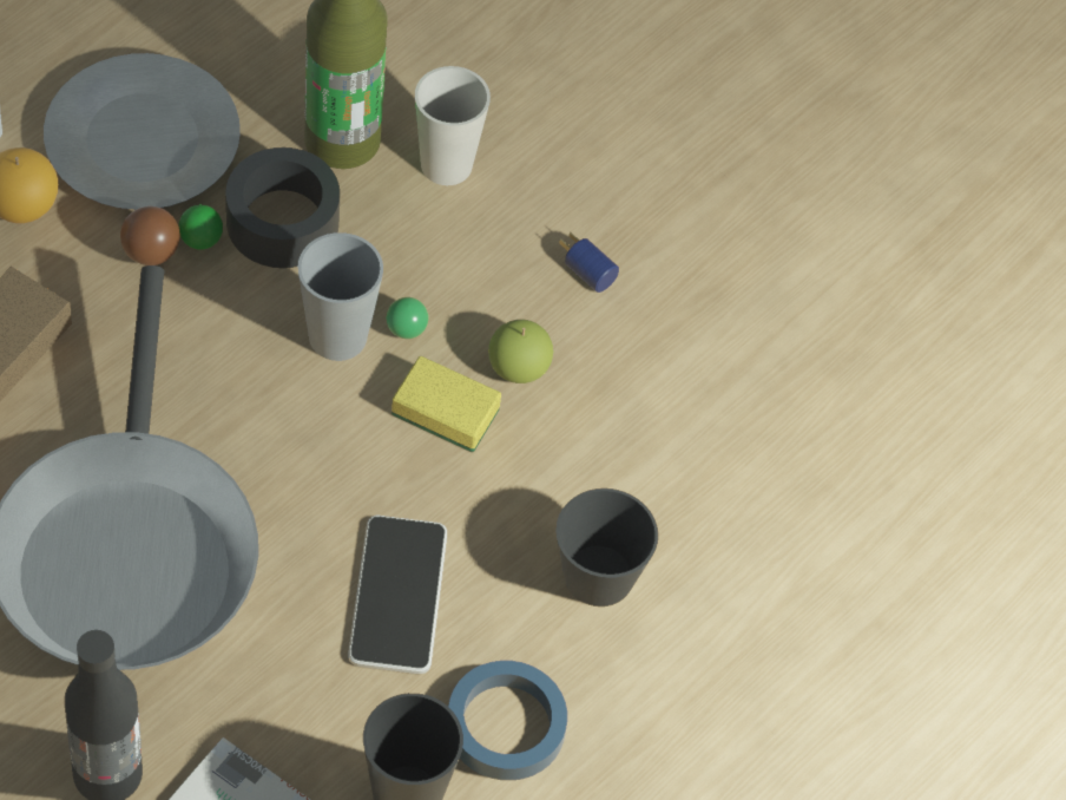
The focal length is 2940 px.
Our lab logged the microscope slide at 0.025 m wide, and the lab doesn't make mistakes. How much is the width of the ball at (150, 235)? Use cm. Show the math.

Depth ≈ 278.5 cm
Edges: (120, 235), (178, 235)
Span in pixels = 178 − 120 = 58 px
Real span = depth × span in pixels ÷ focal length = 278.5 × 58 ÷ 2940 = 5.5 cm
